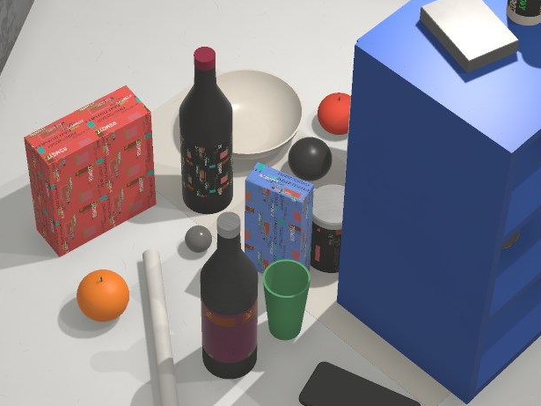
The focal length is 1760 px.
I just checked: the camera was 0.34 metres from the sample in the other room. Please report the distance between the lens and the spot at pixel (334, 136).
approx. 2.72 metres

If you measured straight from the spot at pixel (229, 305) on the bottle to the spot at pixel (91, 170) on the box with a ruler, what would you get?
approx. 0.32 metres

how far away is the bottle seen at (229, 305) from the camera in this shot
approx. 2.3 metres

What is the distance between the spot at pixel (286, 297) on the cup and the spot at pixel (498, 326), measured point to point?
approx. 0.32 metres

